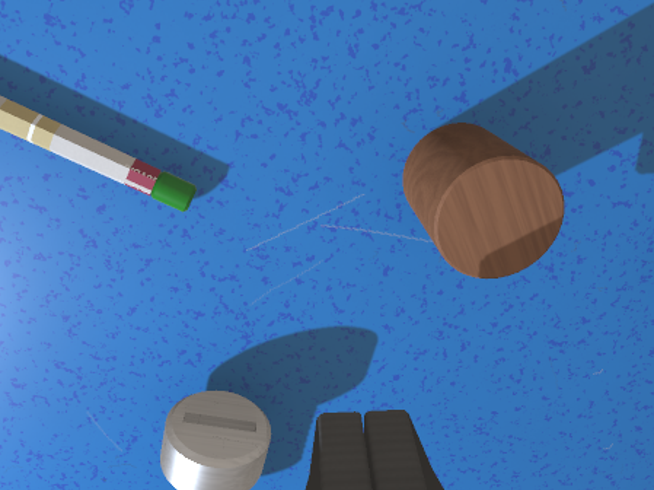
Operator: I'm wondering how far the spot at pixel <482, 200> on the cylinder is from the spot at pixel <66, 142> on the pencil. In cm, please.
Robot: approximately 11.9 cm
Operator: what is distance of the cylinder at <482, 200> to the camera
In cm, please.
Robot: approximately 13.9 cm
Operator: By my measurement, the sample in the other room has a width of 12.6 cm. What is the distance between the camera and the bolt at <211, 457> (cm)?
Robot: approximately 17.6 cm
